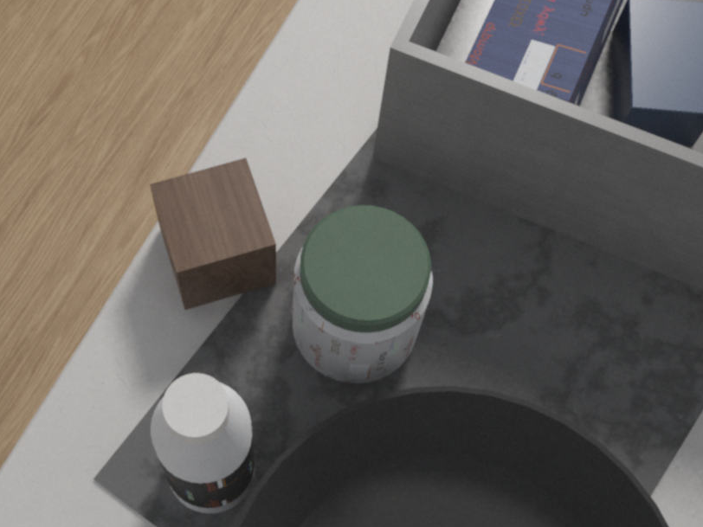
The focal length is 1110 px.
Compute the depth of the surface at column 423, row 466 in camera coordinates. 62.4 centimetres.
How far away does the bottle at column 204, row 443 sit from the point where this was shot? 51.1 centimetres.
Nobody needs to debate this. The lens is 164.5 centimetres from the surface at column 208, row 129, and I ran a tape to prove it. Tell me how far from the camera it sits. 164.5 centimetres.
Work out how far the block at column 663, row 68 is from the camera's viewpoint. 69.3 centimetres.
